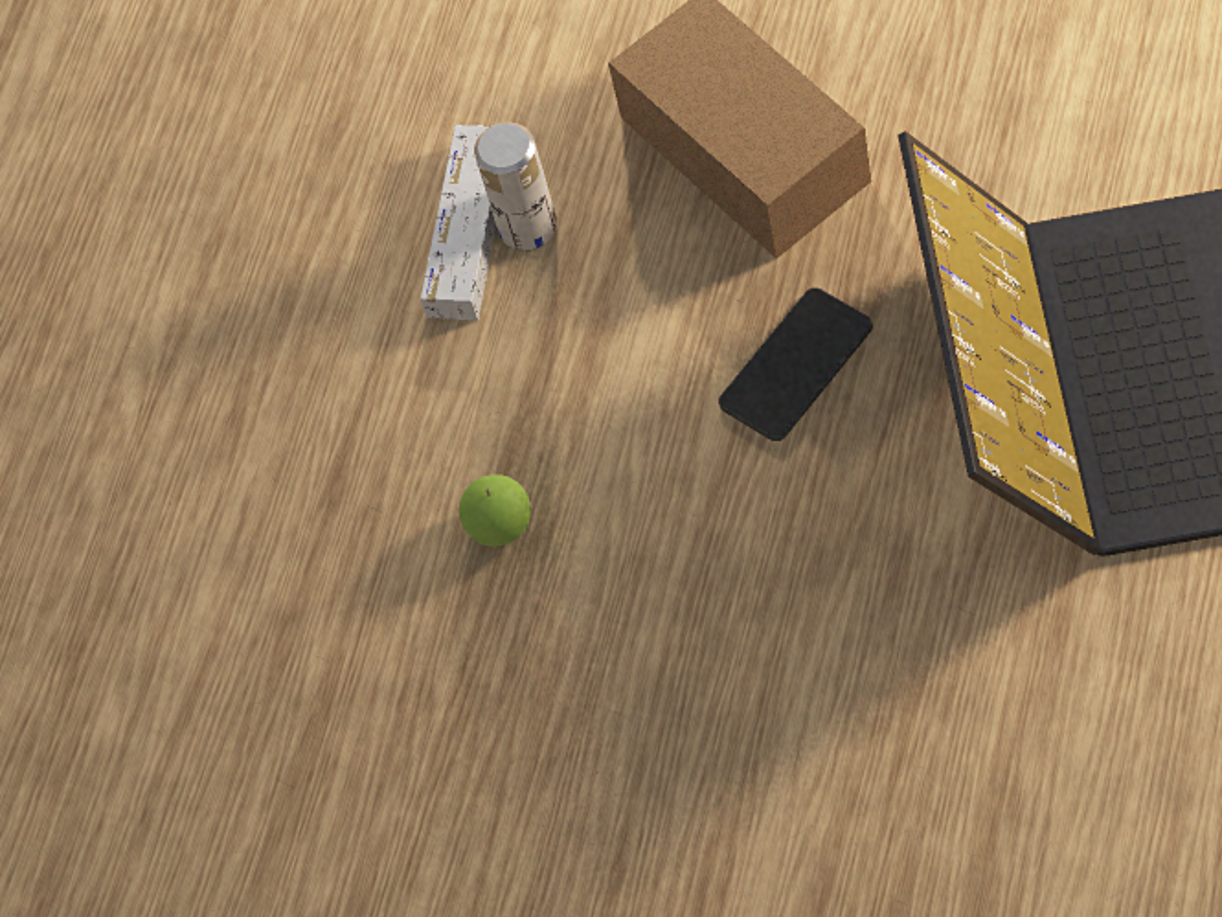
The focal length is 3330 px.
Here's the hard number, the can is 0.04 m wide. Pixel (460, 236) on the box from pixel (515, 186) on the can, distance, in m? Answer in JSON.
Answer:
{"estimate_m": 0.08}
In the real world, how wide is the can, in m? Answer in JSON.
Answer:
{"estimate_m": 0.04}
